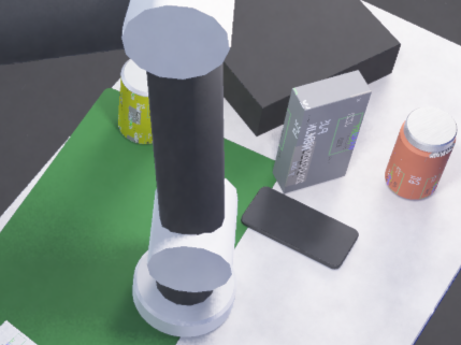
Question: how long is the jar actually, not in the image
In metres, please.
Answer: 0.13

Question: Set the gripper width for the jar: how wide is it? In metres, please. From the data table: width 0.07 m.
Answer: 0.07

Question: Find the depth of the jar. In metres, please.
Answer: 1.66

